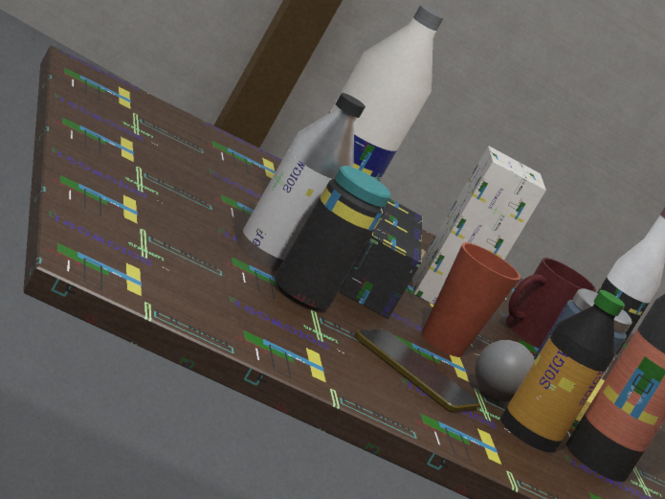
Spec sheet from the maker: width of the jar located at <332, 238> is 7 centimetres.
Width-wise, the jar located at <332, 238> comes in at 7 centimetres.
